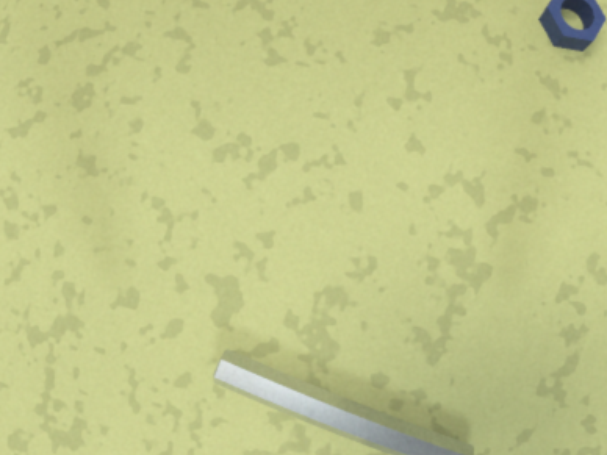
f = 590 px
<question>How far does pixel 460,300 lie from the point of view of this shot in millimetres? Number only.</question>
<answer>149</answer>
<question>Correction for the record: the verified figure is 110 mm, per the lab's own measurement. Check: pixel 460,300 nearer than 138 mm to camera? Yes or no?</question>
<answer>yes</answer>
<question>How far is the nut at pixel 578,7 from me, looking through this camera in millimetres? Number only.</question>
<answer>111</answer>
